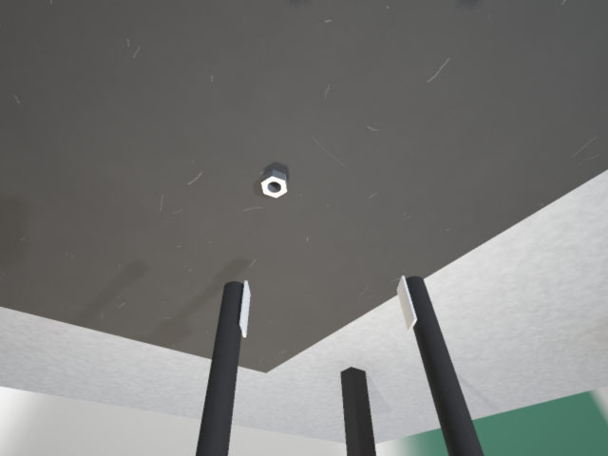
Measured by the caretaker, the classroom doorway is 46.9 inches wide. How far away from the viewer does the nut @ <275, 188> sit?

9.1 inches

